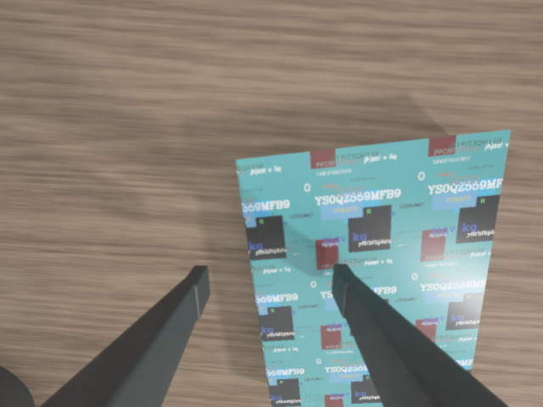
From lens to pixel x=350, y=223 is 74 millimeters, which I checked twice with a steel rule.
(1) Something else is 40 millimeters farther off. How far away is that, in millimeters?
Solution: 114 millimeters
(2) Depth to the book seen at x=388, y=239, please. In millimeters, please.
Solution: 75 millimeters
